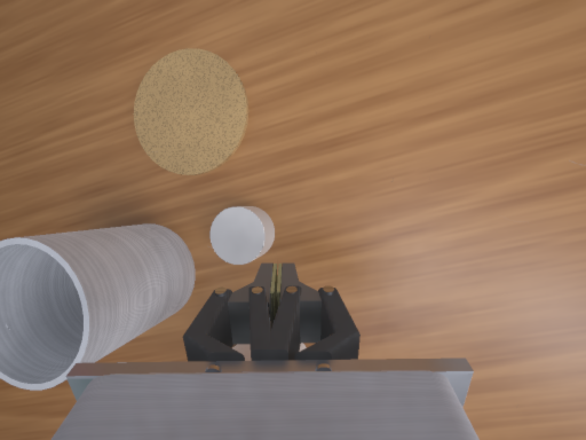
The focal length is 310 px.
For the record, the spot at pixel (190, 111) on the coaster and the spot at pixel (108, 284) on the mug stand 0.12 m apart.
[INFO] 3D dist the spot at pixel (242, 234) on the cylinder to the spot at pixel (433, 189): 0.11 m
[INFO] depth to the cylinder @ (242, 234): 0.18 m
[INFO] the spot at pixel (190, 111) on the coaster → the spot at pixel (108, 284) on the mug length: 0.12 m
